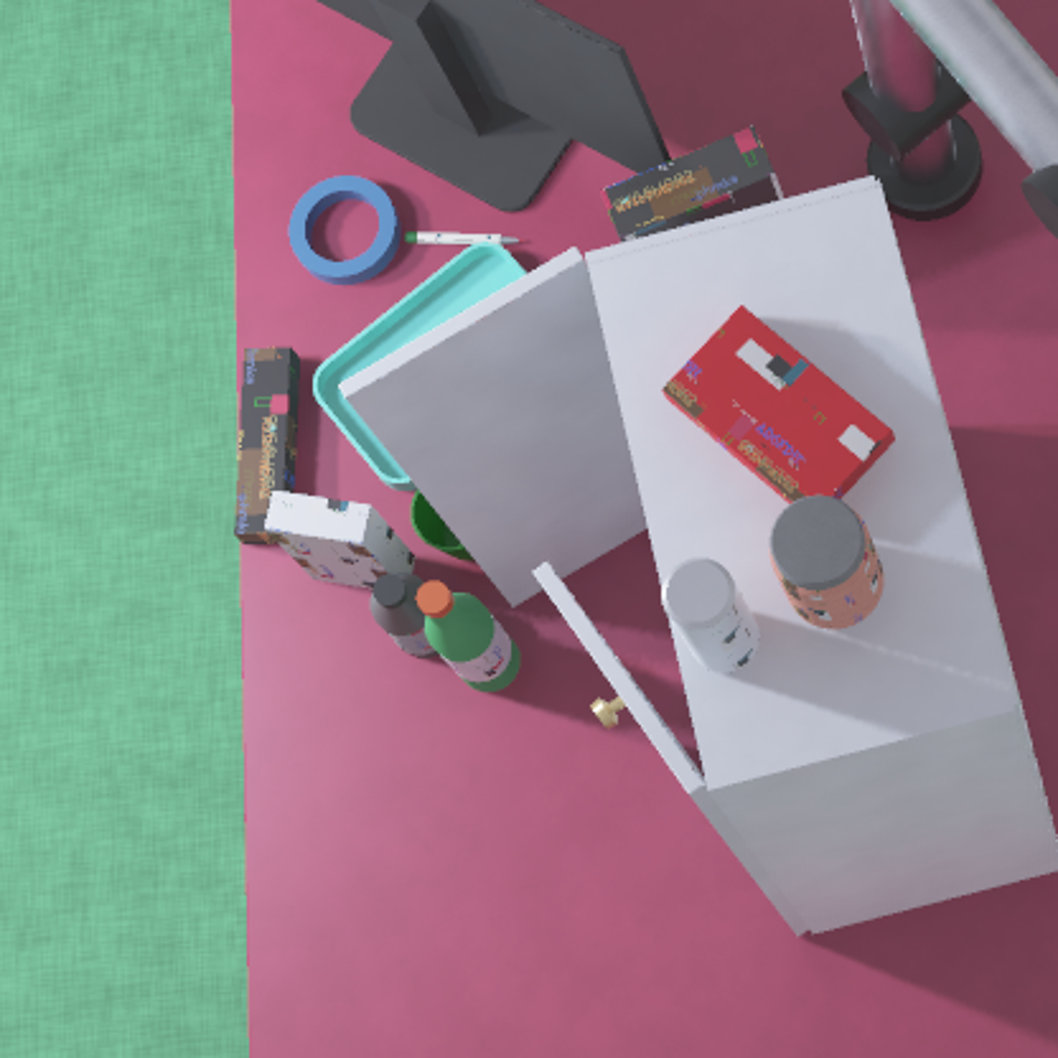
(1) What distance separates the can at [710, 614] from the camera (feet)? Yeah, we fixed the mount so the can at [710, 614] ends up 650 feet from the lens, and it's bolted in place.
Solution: 650 feet can't be right. It looks like about 7.7 feet.
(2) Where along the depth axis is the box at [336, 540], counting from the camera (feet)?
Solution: The box at [336, 540] sits about 10 feet away.
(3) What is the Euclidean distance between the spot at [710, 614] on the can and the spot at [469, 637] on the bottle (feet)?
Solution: Somewhere around 2.3 feet.
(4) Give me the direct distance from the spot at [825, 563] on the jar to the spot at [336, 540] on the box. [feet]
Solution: Around 2.6 feet, point to point.
